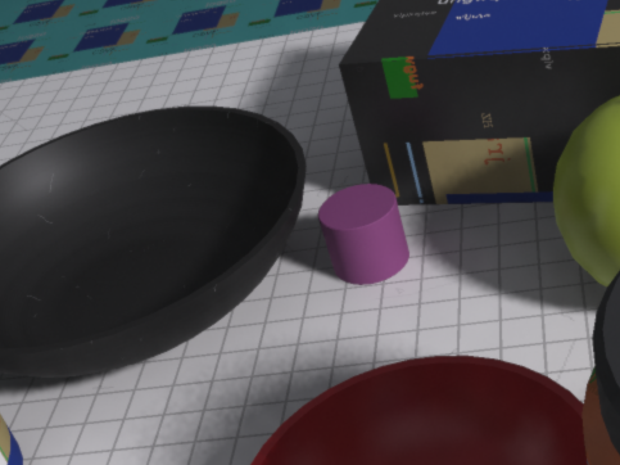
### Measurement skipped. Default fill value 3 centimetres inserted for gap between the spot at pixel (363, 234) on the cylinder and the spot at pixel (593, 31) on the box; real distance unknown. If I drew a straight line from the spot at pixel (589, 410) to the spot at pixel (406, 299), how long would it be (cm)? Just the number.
18.4

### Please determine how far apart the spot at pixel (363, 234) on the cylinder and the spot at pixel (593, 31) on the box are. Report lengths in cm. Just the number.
10.4

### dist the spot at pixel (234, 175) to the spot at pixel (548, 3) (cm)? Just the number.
14

